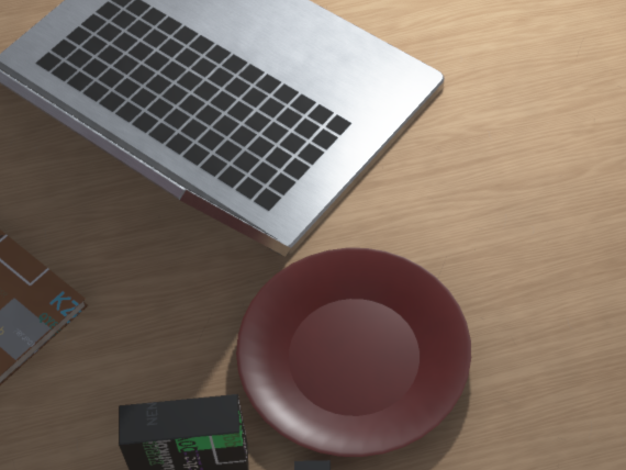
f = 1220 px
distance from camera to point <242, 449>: 82.6 cm
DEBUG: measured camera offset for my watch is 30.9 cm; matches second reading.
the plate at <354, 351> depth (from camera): 91.7 cm
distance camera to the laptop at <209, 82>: 105.5 cm
